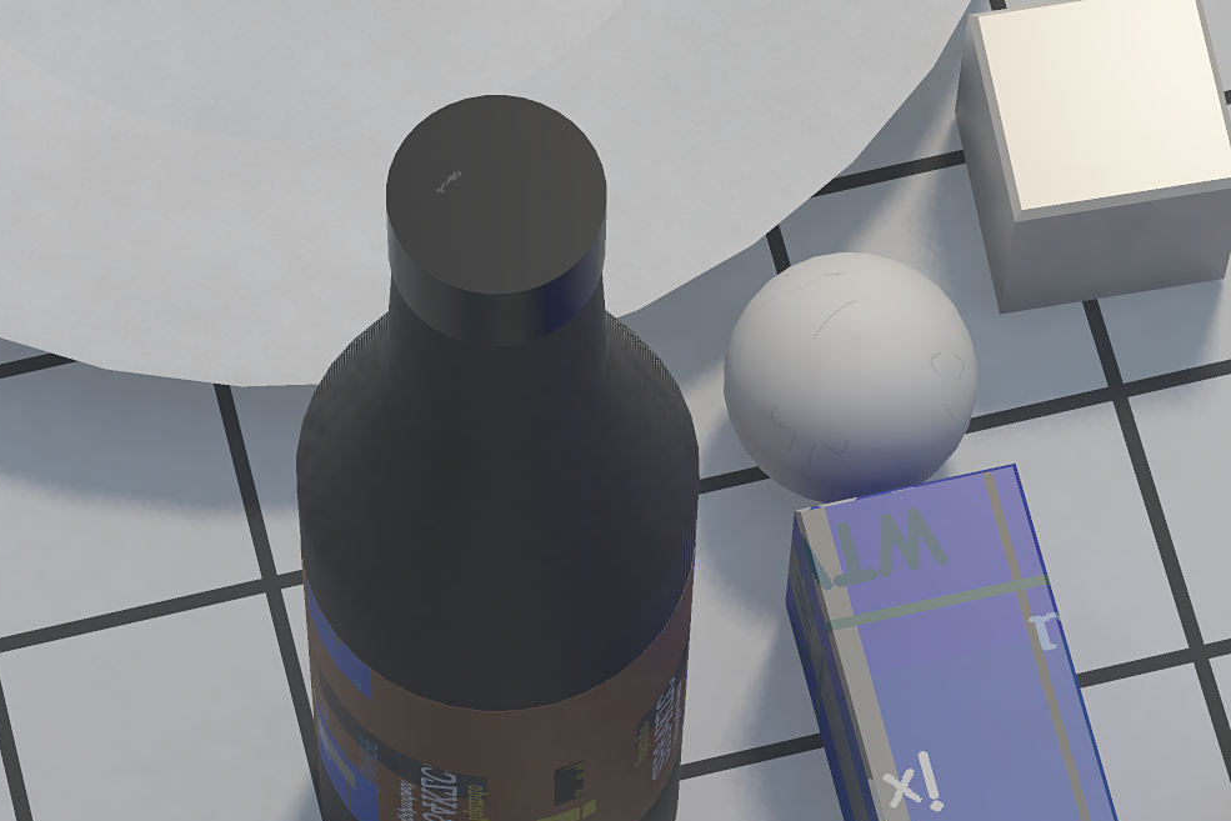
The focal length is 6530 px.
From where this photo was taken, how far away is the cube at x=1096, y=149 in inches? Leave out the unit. 43.2
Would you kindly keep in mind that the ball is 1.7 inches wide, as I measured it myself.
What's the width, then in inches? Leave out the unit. 1.7
